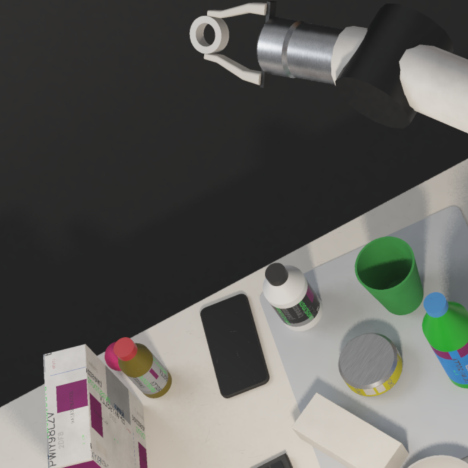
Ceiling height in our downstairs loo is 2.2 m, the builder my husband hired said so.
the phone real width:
0.07 m
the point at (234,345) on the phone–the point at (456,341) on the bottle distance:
0.39 m
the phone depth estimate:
2.68 m
